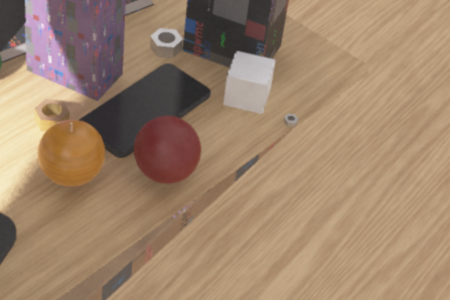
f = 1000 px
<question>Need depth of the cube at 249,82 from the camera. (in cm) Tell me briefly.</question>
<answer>Close to 105.5 cm.</answer>
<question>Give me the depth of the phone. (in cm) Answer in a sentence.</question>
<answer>That's 106.9 cm.</answer>
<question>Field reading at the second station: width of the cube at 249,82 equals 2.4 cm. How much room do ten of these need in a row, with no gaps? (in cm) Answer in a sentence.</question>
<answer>Going by the figure you gave, it's 24 cm.</answer>
